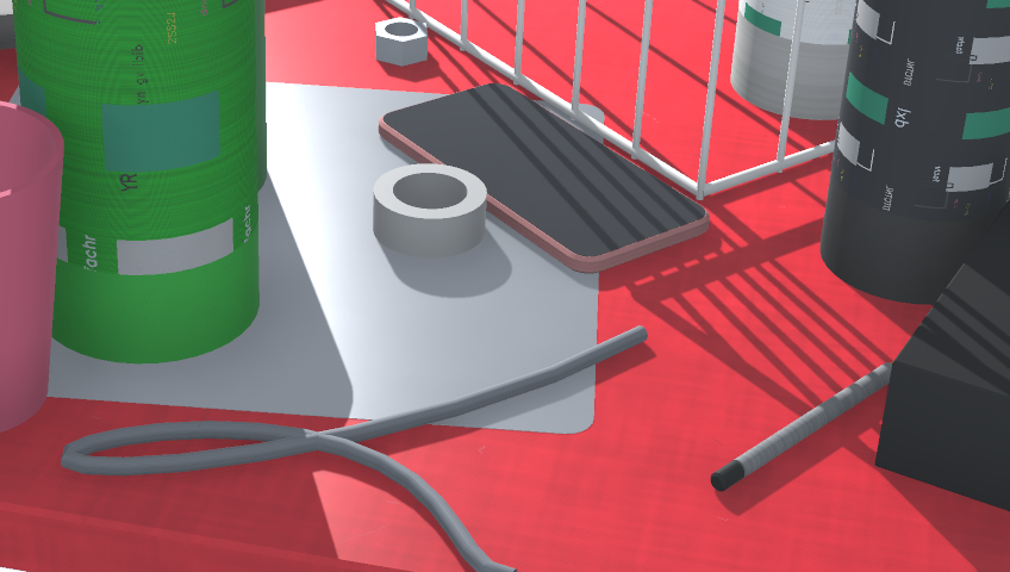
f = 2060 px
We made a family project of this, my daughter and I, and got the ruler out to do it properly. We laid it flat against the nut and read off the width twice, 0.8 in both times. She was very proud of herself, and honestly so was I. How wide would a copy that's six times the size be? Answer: It works out to 4.8 in.
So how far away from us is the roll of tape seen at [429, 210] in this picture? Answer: The z-distance from the camera to the roll of tape seen at [429, 210] is 27.3 in.
